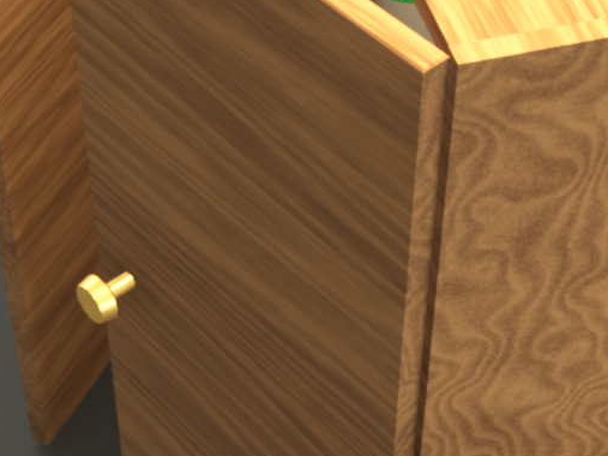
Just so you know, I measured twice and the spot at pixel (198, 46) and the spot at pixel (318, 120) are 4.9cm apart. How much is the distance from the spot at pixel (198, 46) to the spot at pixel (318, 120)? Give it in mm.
49 millimeters
